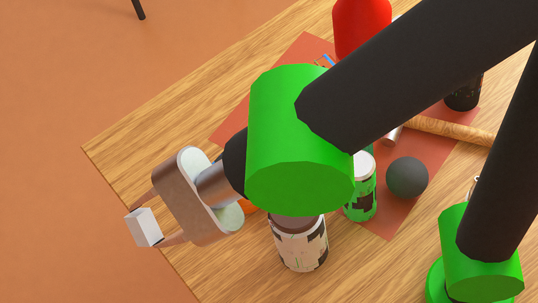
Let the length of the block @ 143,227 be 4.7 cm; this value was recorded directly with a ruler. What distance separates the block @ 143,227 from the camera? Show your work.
True size = 4.7 cm (from the question)
Edges: (135, 209), (152, 245)
Size in pixels = √((152 - 135)² + (245 - 209)²) = 40 px
Focal length ≈ 670 px
Depth = focal length × true size / size in pixels = 670 × 4.7 / 40 = 78.7 cm
